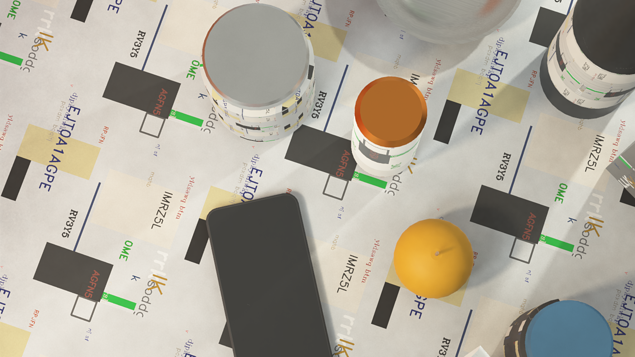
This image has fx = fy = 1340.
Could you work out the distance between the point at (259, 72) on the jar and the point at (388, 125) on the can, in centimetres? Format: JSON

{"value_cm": 10.4}

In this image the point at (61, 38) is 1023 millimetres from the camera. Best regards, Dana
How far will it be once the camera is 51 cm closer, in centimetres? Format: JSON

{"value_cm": 51.3}

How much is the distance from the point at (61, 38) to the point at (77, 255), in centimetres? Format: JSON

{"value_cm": 16.8}

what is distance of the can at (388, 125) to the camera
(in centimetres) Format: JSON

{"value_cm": 88.4}

